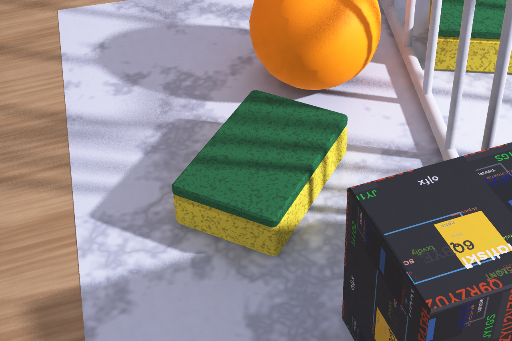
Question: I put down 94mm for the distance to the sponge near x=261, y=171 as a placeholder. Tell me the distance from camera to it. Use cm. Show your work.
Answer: Real size: about 6.1 cm
Endpoints: (212, 136), (312, 202)
Size in pixels = sqrt((312 - 212)^2 + (202 - 136)^2) = 120 px
Focal length: about 870 px
Depth = focal length * real size / size in pixels = 870 * 6.1 / 120 = 44.2 cm
